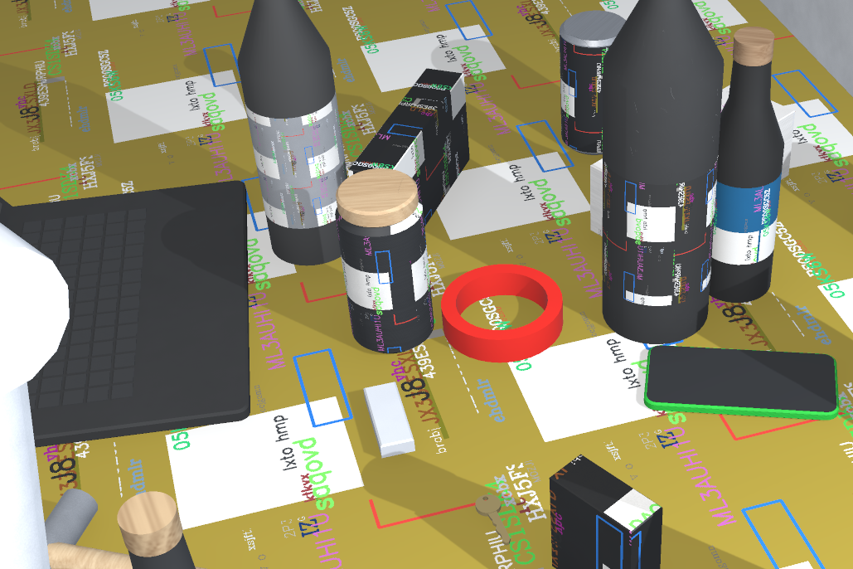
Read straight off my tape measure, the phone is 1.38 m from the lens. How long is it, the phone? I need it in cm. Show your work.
Distance from the camera ≈ 138.0 cm, as given
Endpoints: (646, 376), (837, 387)
Apparent size = √((837 - 646)² + (387 - 376)²) = 191 px
Focal length ≈ 1440 px
True size = distance from the camera · apparent size / focal length = 138.0 · 191 / 1440 = 18.3 cm
